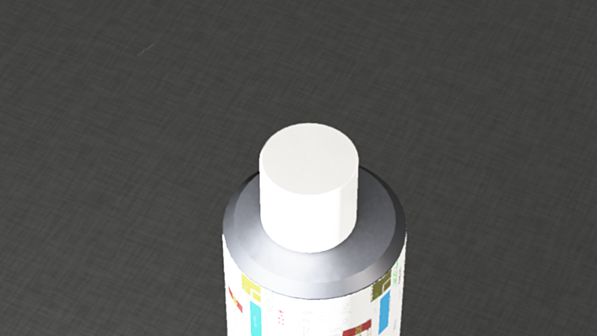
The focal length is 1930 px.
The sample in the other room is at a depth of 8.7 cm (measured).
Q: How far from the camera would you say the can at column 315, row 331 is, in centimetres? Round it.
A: approximately 69 cm
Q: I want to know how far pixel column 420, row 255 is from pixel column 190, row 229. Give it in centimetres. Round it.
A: approximately 13 cm
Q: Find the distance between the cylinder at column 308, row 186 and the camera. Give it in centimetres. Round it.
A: approximately 66 cm
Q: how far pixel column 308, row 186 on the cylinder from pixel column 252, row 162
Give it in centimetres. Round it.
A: approximately 45 cm
